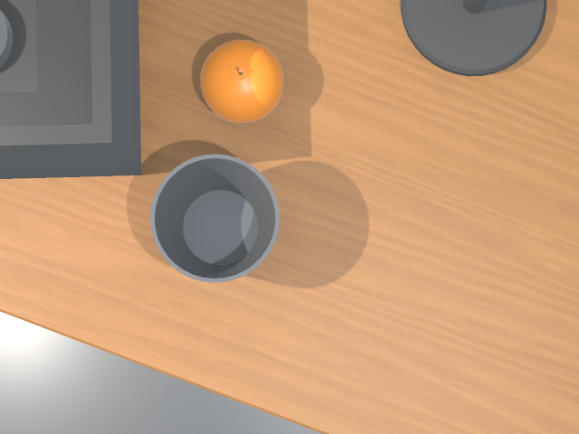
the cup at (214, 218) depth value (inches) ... 38.1
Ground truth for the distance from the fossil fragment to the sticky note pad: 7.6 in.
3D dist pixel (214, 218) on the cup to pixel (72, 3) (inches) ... 8
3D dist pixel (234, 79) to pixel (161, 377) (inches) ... 36.5
